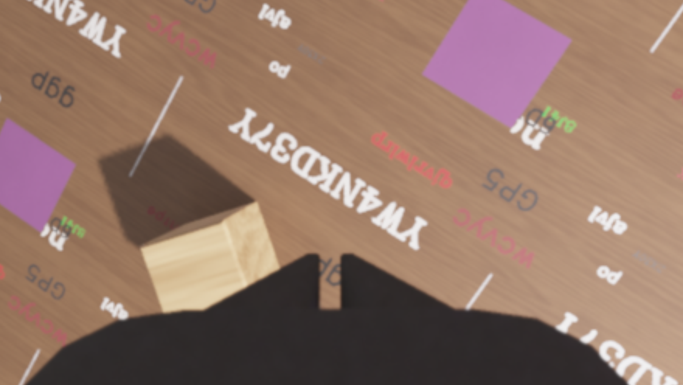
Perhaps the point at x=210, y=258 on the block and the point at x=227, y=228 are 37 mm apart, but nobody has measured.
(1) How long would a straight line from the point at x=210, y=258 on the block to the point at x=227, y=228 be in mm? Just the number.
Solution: 17
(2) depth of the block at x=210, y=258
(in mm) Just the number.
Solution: 224
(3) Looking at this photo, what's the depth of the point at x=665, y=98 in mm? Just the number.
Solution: 222
